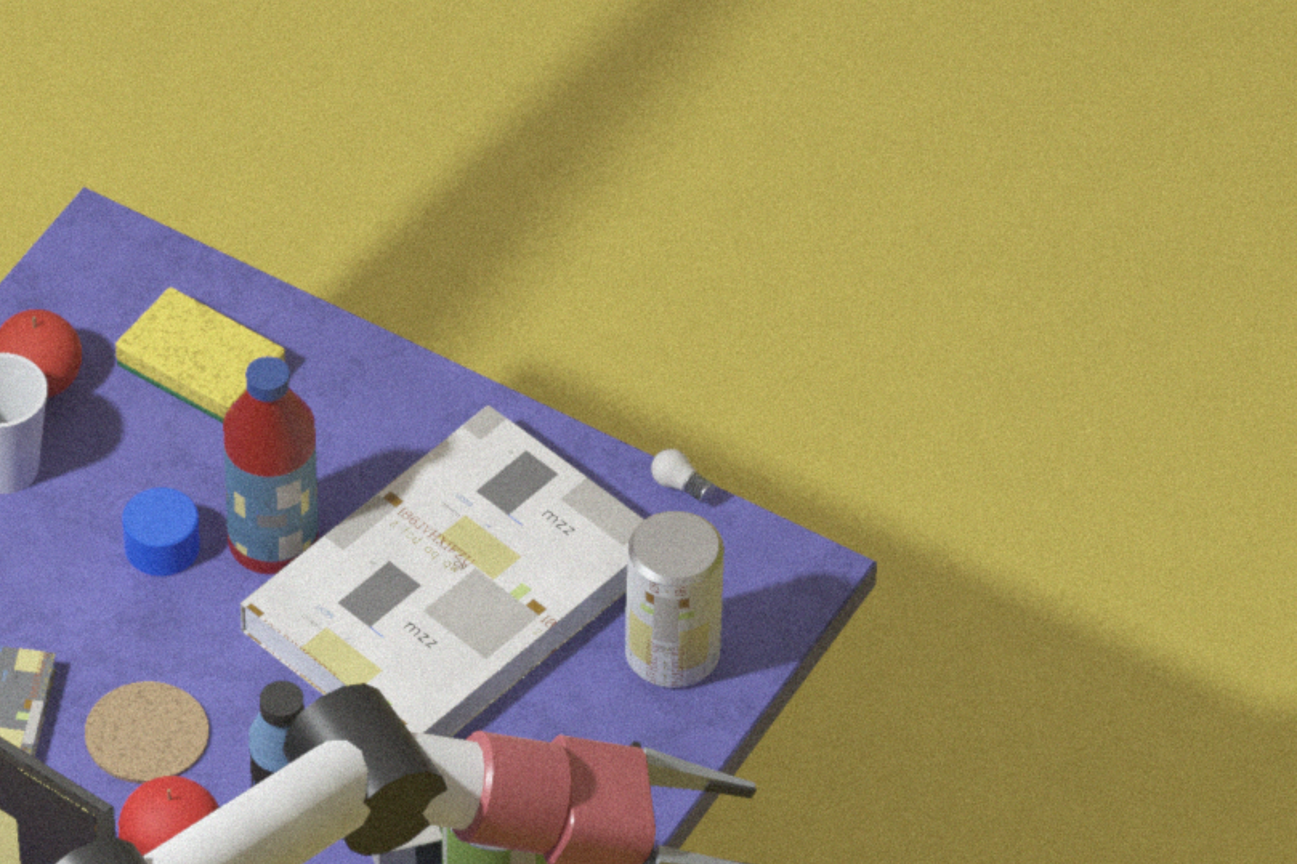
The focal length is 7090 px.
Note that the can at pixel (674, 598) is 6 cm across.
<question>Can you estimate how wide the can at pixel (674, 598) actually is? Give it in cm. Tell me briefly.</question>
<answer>6 cm</answer>
